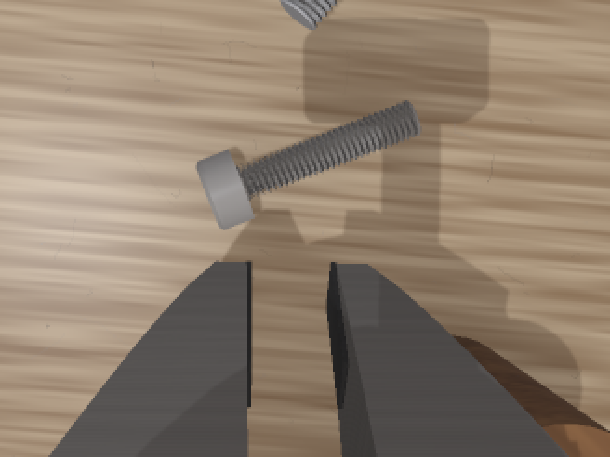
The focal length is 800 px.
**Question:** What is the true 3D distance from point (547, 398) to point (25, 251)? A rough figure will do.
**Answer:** 13 centimeters

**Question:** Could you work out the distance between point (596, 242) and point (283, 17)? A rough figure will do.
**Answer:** 11 centimeters

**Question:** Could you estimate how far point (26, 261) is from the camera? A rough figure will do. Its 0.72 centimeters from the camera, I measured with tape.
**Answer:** I think there's been a mix-up: it looks like 21 centimeters, not 0.72 centimeters.

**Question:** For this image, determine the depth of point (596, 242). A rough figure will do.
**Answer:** 23 centimeters

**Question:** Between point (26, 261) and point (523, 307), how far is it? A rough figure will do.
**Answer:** 14 centimeters

